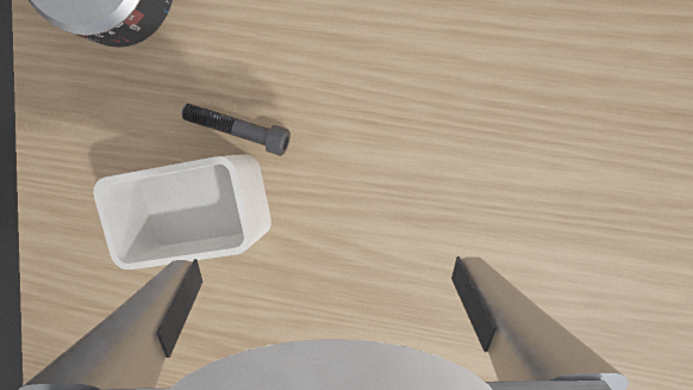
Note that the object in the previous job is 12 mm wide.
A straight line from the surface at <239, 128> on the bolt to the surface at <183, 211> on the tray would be 77 mm long.
